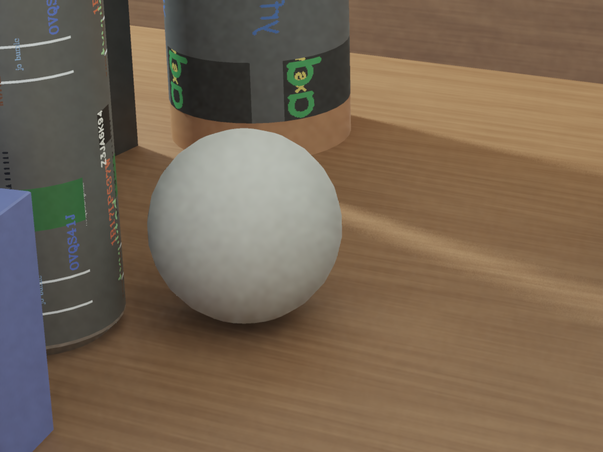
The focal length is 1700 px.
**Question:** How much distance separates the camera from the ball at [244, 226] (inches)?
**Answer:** ~18.4 inches.

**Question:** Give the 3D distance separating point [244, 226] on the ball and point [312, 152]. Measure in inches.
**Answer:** ~6.6 inches.

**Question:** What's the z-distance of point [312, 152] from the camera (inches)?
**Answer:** ~24.8 inches.

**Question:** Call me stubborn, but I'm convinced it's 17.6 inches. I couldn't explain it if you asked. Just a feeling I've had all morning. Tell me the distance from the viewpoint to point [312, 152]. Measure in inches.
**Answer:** ~24.8 inches.

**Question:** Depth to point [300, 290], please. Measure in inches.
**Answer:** ~18.9 inches.

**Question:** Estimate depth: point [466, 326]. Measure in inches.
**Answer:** ~19.5 inches.

